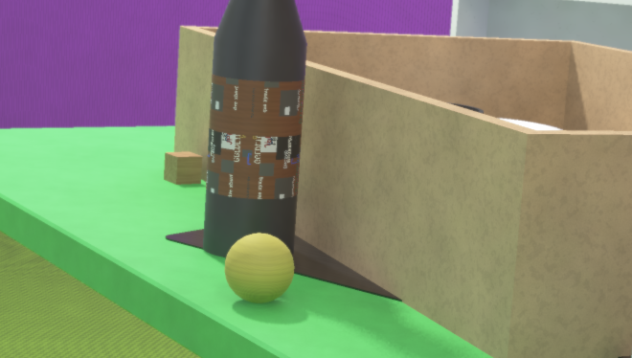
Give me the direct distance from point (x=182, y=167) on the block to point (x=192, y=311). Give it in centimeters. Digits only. 37.3
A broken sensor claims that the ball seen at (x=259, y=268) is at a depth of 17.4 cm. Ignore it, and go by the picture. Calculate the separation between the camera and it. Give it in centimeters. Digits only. 81.9
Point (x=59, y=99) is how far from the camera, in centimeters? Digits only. 417.3
